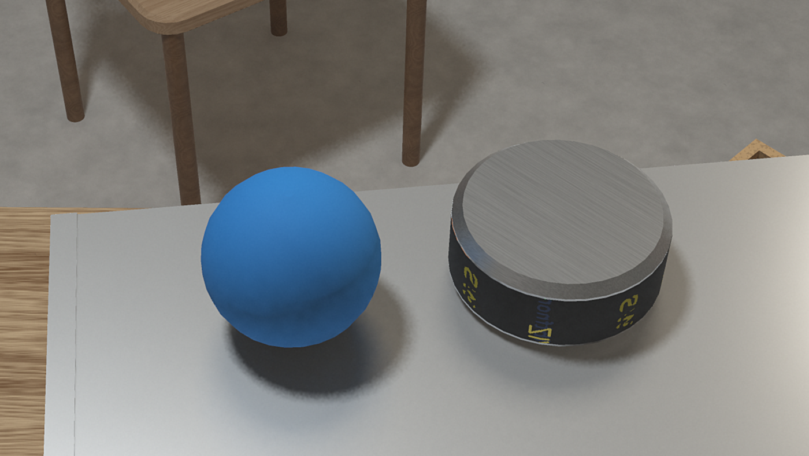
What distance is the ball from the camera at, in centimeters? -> 52.6 centimeters
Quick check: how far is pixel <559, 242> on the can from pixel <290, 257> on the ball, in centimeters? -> 10.5 centimeters
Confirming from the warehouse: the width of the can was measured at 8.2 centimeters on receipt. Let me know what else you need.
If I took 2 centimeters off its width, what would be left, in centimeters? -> 6.2 centimeters
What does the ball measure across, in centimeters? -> 6.5 centimeters
